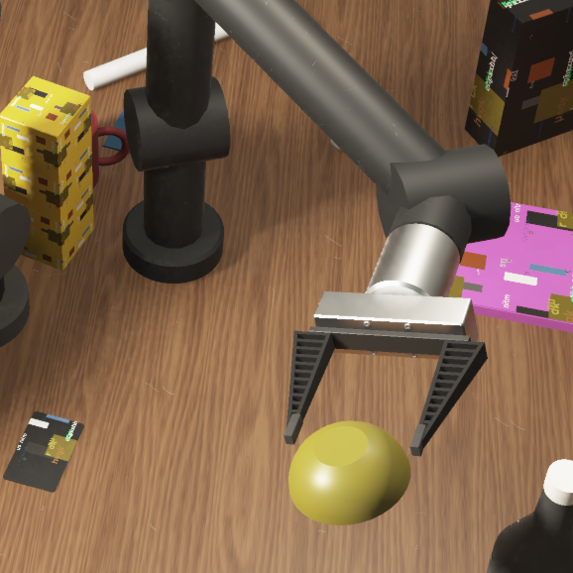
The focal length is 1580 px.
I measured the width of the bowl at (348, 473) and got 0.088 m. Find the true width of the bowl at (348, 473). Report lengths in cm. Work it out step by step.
Actual size = 8.8 cm (given)
There's nothing to calculate: the width is 8.8 cm.
